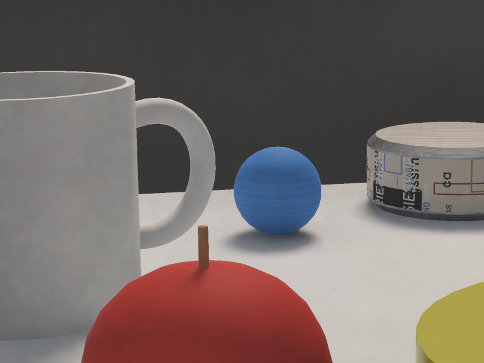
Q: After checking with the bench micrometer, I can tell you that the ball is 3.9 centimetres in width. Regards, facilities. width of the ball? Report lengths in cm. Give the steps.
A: Real size = 3.9 cm, as given
So the width is 3.9 cm.
